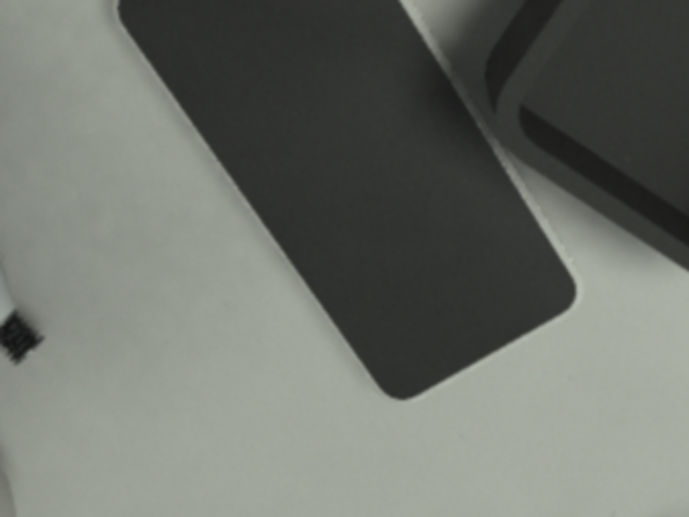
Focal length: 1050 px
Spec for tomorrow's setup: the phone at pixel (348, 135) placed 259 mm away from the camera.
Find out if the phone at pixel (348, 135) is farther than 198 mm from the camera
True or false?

True

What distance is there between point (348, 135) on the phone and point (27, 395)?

128 mm

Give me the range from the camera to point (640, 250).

291 mm

